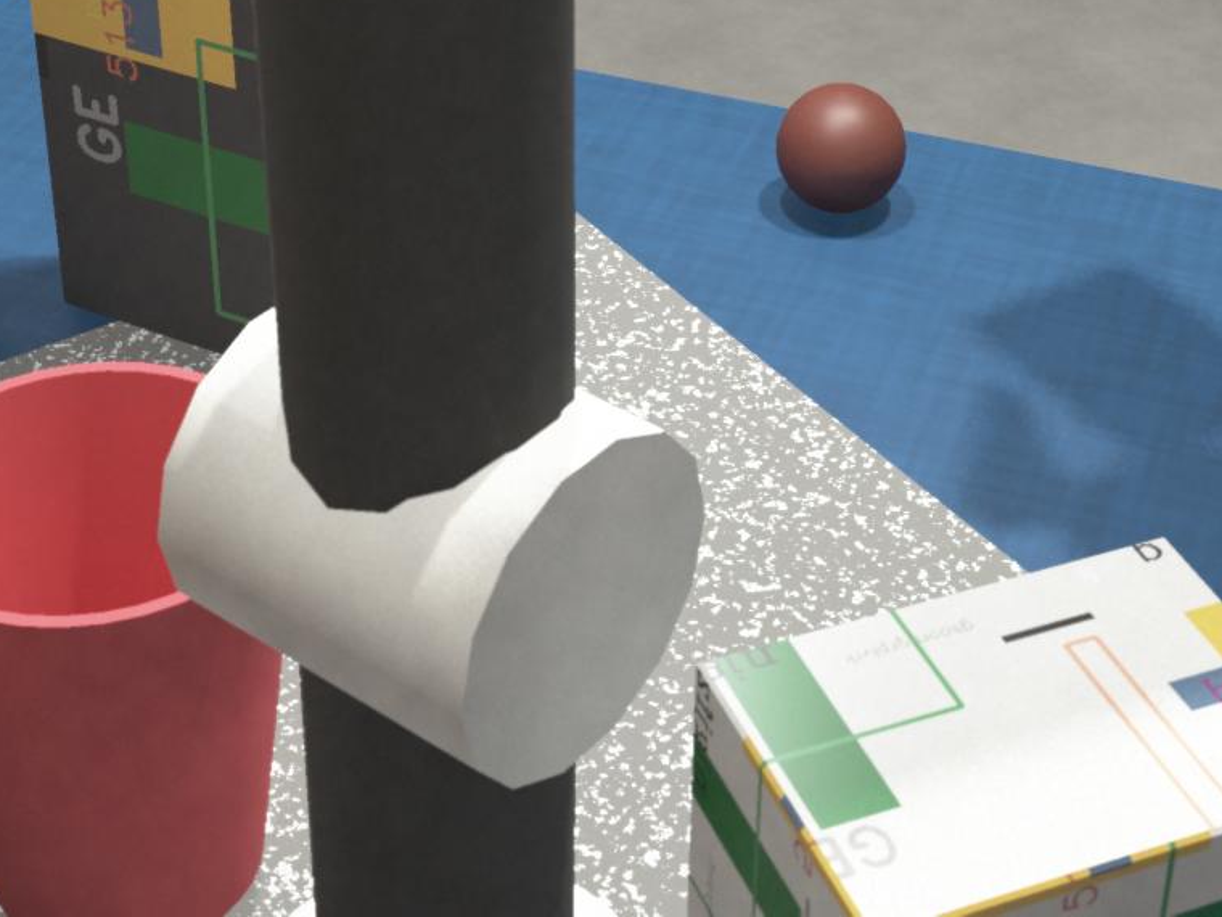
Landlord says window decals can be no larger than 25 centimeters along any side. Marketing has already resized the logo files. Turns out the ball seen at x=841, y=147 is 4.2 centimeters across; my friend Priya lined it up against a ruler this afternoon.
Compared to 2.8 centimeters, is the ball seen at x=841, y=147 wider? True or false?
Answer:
true
